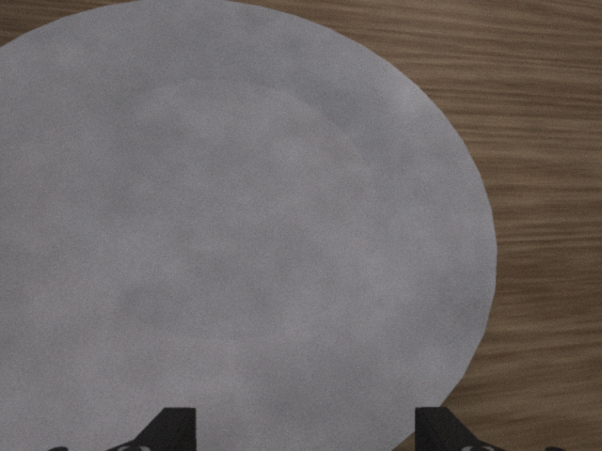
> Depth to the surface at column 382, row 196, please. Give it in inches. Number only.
8.2
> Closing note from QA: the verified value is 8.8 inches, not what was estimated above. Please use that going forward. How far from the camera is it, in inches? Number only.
8.8
